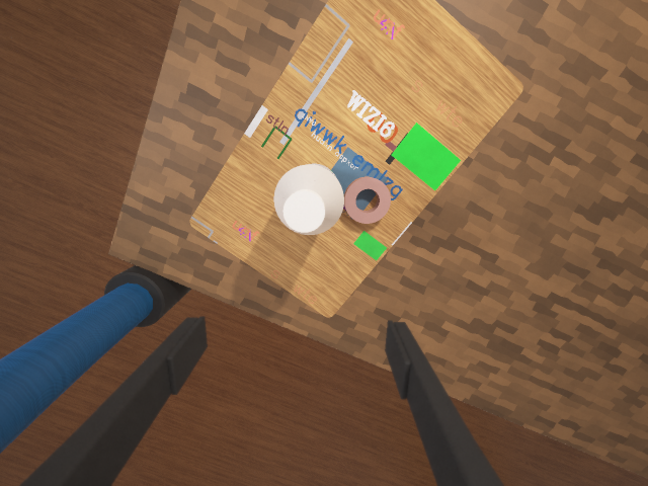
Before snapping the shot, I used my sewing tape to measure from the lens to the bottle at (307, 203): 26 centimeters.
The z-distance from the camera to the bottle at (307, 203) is 26 centimeters.
